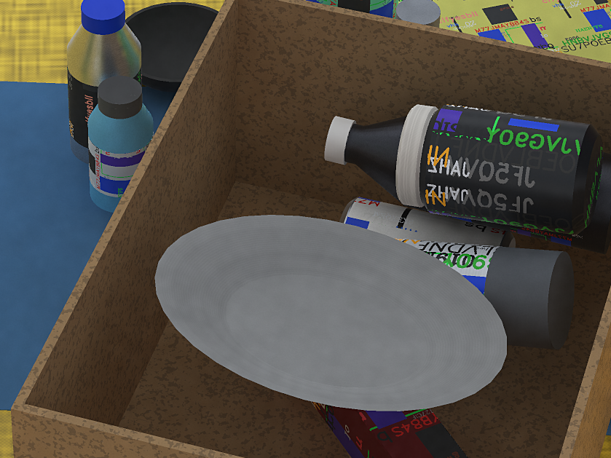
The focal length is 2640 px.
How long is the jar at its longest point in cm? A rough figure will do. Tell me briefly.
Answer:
The true length of the jar, not its pixel size, is 13 cm.
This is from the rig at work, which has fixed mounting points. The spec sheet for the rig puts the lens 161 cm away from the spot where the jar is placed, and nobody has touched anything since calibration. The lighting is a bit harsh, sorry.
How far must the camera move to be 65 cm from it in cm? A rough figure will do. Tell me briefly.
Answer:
That would be 96 cm.
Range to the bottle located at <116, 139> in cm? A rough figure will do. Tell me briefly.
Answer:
The camera is separated from the bottle located at <116, 139> by 178 cm.
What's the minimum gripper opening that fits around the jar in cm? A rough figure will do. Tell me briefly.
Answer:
The jar measures 7 cm across.
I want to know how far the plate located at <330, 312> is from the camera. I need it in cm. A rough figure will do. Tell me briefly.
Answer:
The range from the camera to the plate located at <330, 312> is 157 cm.
